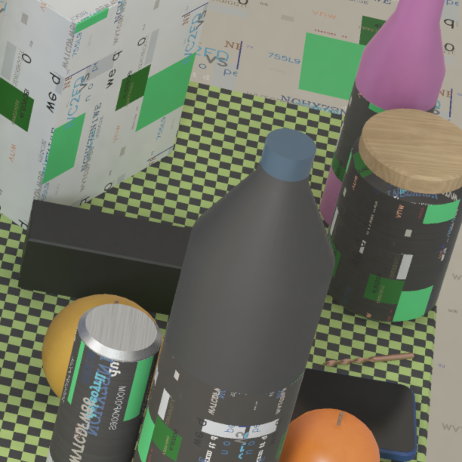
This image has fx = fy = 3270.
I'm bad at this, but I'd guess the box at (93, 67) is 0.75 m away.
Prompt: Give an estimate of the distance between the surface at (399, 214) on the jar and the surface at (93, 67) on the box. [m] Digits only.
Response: 0.23

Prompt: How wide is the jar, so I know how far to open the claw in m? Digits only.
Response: 0.09

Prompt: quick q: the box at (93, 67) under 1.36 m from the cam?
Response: No

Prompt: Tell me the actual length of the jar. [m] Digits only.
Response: 0.15

